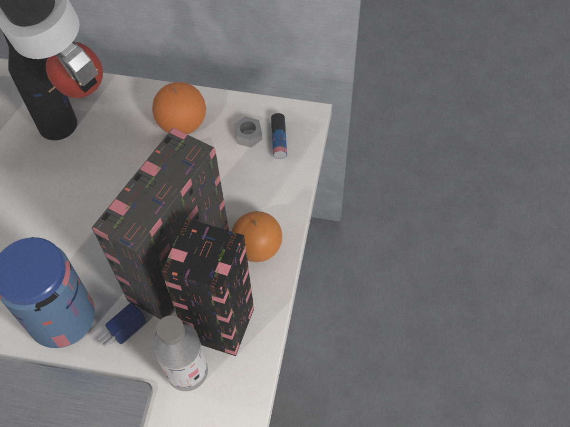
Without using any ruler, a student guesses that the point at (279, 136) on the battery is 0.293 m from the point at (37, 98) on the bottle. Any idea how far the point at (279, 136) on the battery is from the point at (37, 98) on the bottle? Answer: My estimate is 0.347 m.
